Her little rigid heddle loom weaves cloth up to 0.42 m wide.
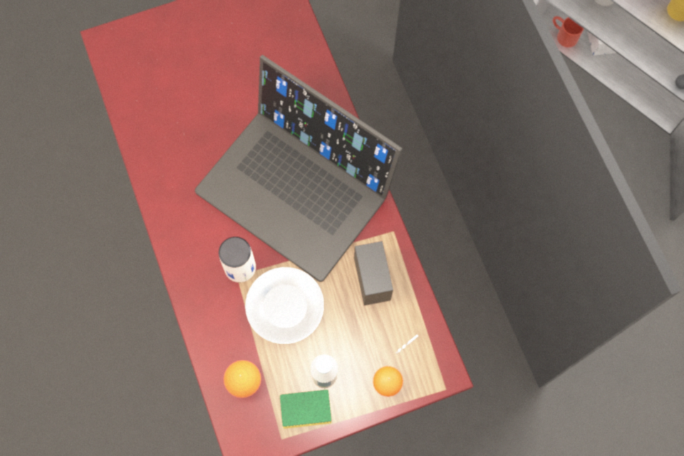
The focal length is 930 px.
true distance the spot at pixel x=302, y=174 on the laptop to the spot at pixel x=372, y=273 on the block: 0.3 m.
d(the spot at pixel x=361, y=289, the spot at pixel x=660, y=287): 0.6 m.
